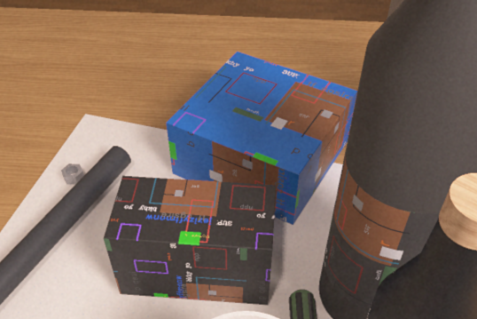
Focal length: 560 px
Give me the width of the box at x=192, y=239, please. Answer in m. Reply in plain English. 0.125 meters or so.
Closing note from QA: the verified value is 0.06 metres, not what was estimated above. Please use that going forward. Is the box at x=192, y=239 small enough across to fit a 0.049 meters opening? no
